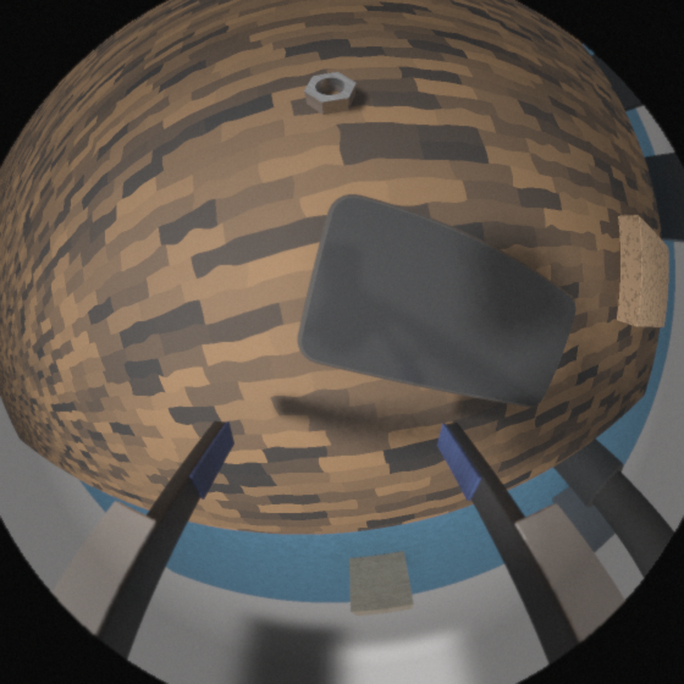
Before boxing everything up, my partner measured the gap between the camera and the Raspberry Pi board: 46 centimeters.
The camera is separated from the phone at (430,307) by 9 centimeters.
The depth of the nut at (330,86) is 6 centimeters.
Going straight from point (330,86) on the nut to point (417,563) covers 293 centimeters.
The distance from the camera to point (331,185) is 8 centimeters.
